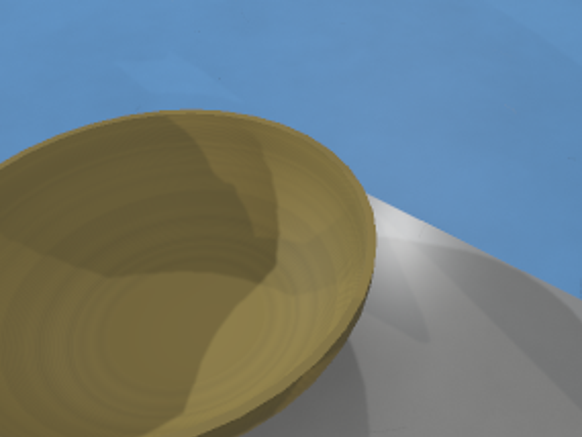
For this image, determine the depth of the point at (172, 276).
24.1 cm
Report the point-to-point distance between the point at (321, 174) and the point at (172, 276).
7.4 cm
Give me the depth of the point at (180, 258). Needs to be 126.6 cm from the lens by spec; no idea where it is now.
24.7 cm
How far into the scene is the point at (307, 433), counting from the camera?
18.6 cm
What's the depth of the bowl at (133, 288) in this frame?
23.9 cm
